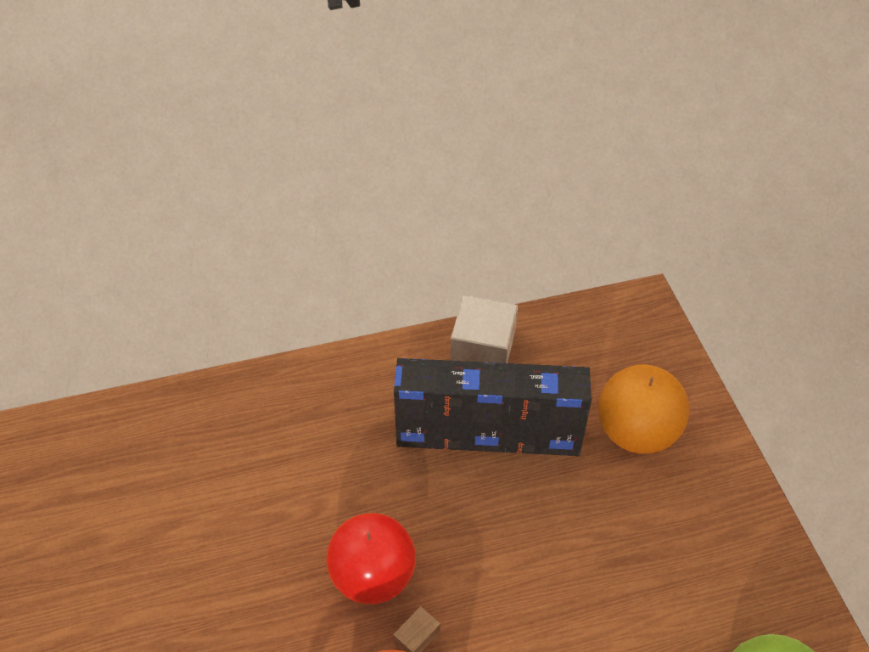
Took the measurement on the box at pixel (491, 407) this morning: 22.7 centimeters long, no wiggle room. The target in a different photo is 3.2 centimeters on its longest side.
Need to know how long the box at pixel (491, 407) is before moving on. 22.7 centimeters
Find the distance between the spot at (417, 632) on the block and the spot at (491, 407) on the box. 26.8 centimeters
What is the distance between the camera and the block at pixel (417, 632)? 109 centimeters
